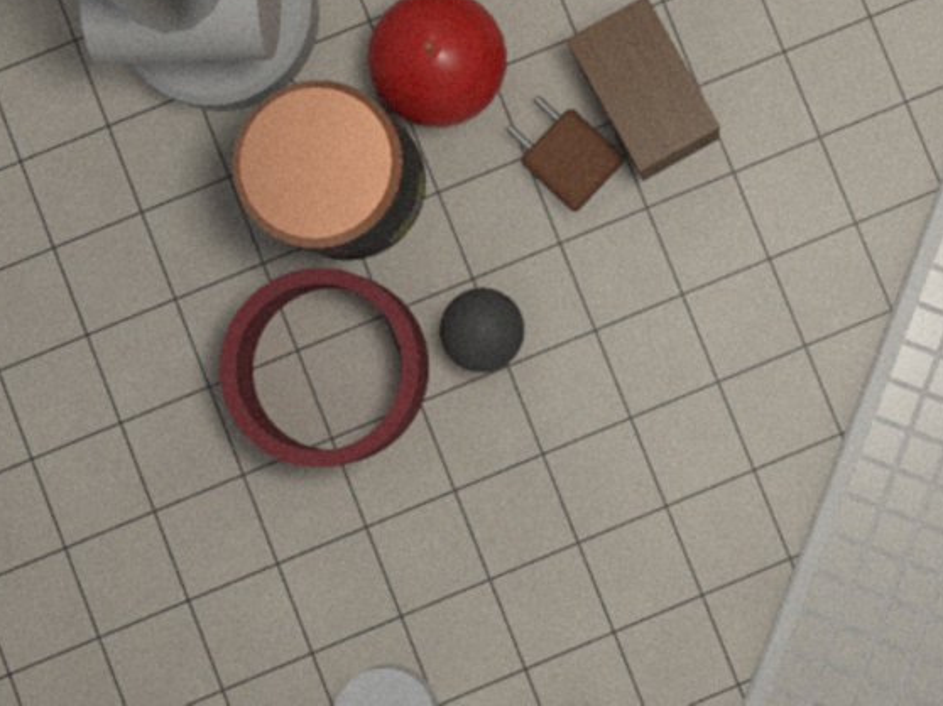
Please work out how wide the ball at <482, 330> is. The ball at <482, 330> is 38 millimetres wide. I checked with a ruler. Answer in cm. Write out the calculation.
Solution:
True size ≈ 3.8 cm (your figure)
So the width is 3.8 cm.
